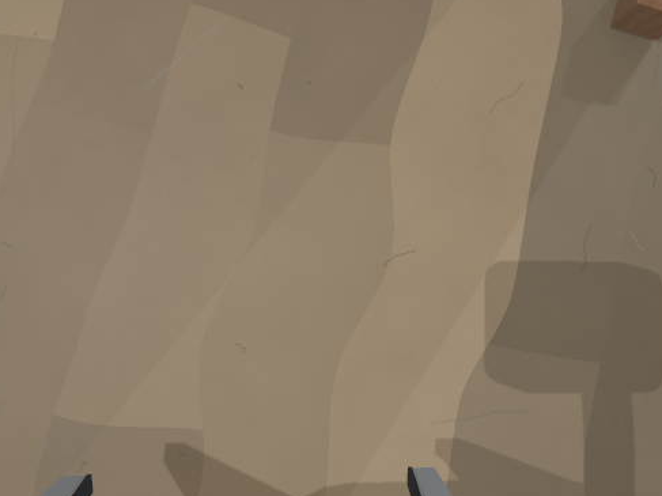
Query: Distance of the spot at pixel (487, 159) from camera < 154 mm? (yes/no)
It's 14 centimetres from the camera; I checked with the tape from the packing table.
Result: yes
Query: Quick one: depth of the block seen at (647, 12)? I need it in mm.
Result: The depth is 133 mm.
